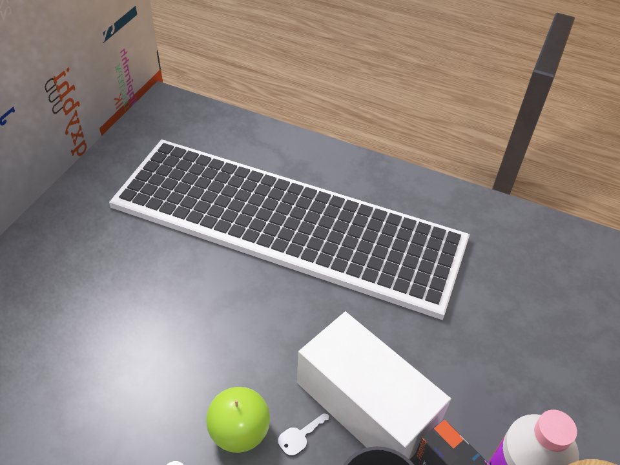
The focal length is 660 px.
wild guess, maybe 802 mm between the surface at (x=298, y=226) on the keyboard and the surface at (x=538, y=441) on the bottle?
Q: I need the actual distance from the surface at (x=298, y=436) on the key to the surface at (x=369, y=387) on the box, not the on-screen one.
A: Measured point to point, the surface at (x=298, y=436) on the key and the surface at (x=369, y=387) on the box are 92 mm apart.
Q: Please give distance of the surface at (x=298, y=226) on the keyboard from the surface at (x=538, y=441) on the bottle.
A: As the crow flies, the surface at (x=298, y=226) on the keyboard to the surface at (x=538, y=441) on the bottle is 387 mm.
